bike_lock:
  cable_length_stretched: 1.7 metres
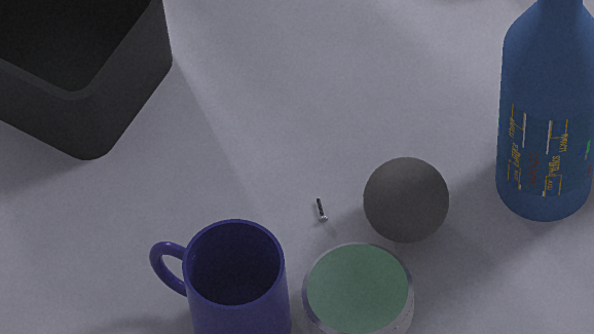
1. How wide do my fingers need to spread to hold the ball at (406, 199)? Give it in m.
0.06 metres
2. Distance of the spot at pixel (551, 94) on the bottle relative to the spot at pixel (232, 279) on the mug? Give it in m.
0.3 metres
